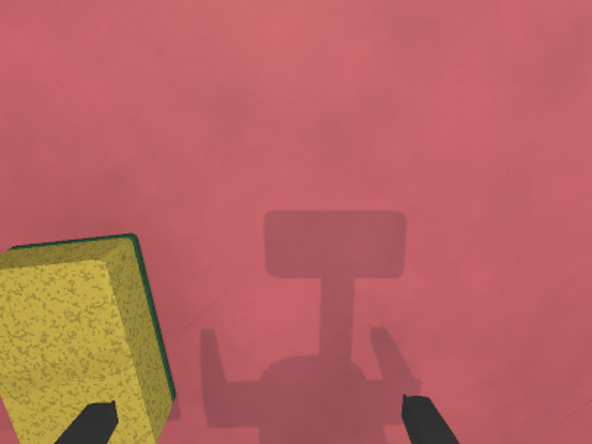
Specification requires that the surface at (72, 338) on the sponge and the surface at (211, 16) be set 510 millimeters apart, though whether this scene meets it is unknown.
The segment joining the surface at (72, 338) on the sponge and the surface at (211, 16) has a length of 145 millimeters.
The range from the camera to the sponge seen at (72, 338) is 167 millimeters.
